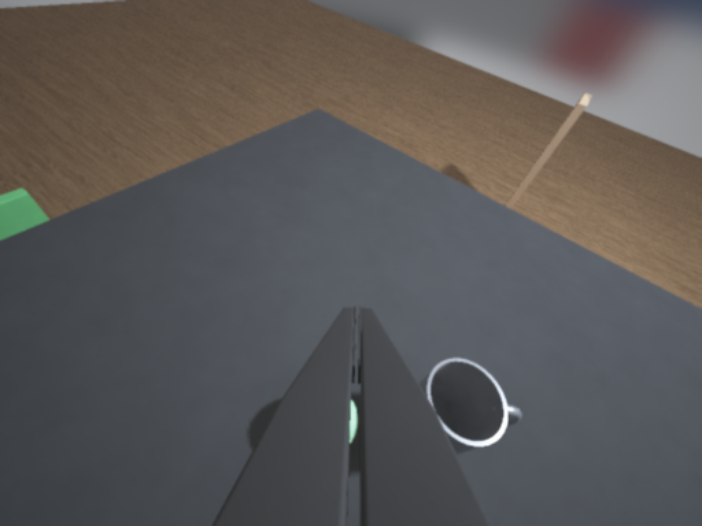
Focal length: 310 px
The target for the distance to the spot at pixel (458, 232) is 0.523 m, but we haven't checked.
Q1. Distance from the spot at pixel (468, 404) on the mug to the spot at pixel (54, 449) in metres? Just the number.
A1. 0.418

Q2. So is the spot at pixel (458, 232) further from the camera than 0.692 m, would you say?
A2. no

